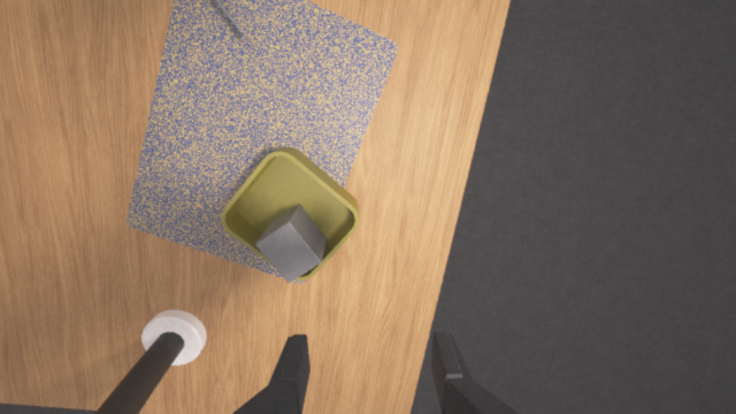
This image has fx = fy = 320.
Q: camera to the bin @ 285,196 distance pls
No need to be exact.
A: 45 cm
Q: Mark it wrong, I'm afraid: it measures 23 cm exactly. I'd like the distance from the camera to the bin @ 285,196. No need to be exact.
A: 23 cm
